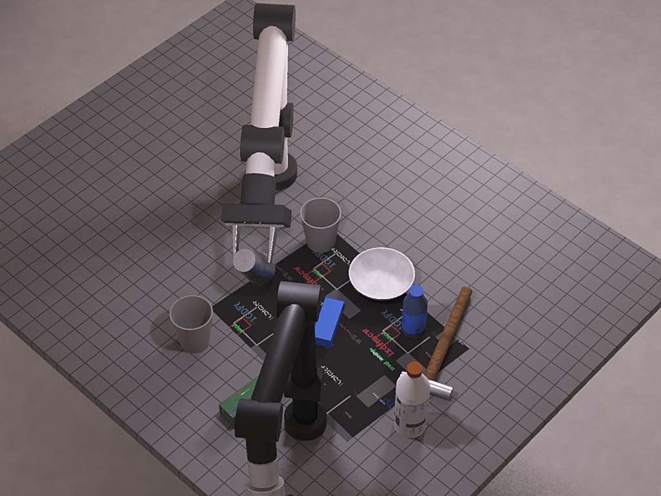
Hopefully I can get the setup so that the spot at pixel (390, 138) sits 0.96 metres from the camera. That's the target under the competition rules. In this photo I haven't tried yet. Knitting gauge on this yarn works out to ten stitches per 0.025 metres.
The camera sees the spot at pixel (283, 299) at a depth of 2.38 metres.
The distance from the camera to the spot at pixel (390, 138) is 3.3 metres.
